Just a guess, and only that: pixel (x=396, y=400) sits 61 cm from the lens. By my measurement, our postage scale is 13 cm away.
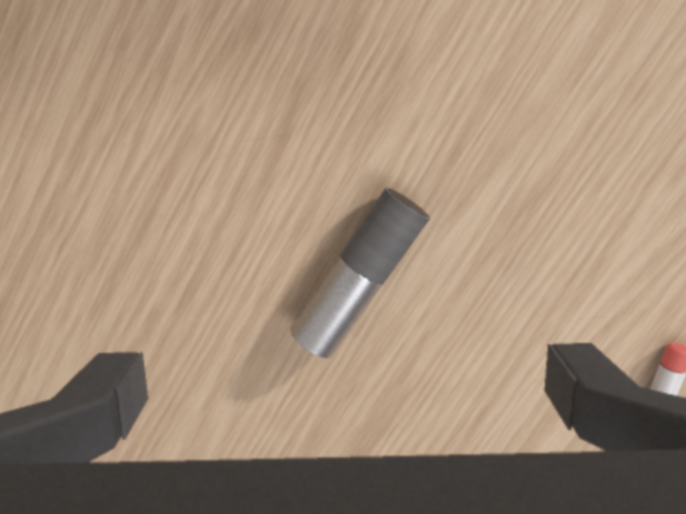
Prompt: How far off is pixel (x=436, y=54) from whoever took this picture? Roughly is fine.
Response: 24 cm

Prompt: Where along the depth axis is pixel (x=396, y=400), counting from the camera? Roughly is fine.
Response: 29 cm

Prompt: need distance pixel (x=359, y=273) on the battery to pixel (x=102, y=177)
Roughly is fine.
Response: 11 cm

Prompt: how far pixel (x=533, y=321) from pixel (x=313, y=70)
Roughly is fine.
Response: 14 cm

